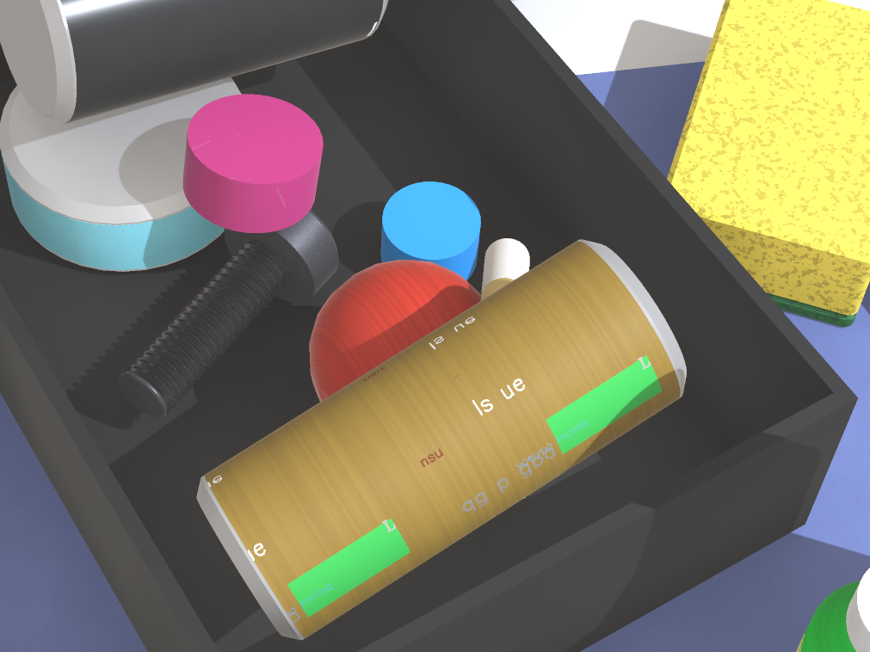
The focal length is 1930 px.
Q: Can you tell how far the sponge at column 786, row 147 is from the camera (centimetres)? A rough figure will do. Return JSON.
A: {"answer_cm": 65}
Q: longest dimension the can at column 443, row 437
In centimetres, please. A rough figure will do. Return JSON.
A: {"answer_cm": 13}
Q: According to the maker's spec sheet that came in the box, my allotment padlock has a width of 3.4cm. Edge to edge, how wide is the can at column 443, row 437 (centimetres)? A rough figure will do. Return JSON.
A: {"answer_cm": 5}
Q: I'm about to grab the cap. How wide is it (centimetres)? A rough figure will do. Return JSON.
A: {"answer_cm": 4}
